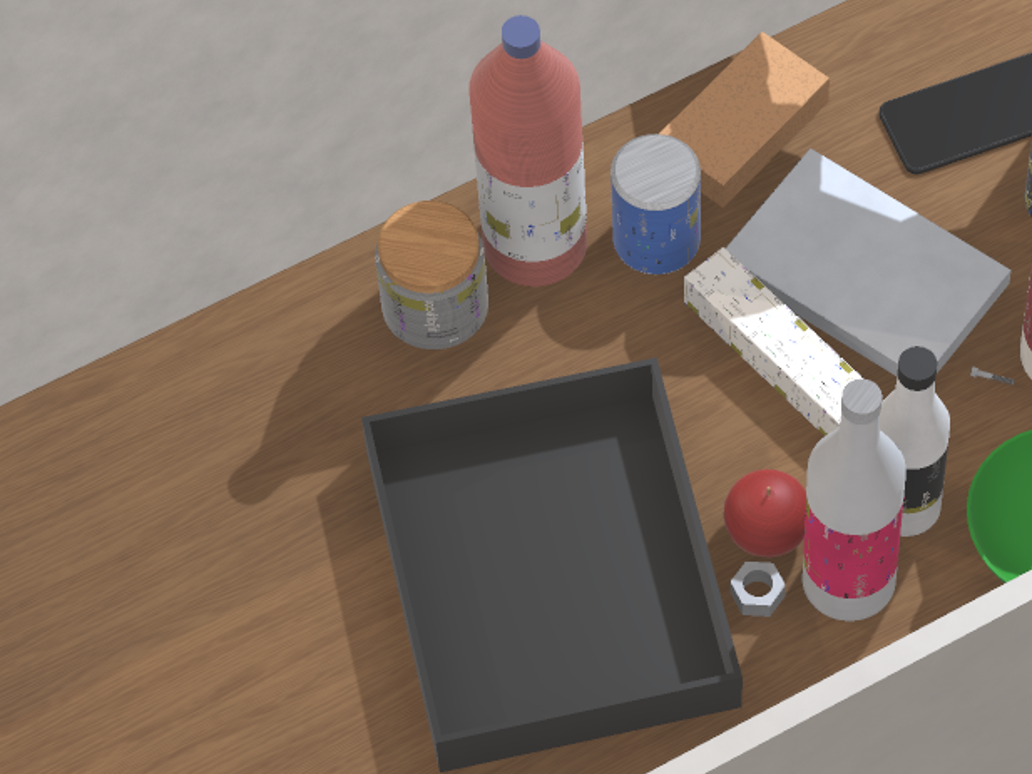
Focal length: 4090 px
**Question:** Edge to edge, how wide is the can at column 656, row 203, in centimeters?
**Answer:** 7 cm

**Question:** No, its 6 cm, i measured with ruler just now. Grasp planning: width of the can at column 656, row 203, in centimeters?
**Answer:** 6 cm

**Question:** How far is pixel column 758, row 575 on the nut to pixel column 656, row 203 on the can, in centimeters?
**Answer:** 27 cm

